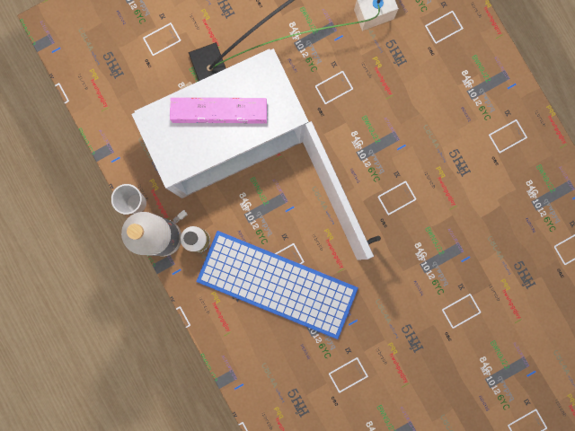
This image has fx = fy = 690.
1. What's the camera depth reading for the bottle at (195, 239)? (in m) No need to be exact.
1.5 m
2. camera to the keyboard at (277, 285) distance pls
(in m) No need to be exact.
1.6 m
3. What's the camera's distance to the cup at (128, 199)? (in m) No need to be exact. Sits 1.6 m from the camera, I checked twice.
1.6 m
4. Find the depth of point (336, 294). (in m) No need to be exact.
1.6 m
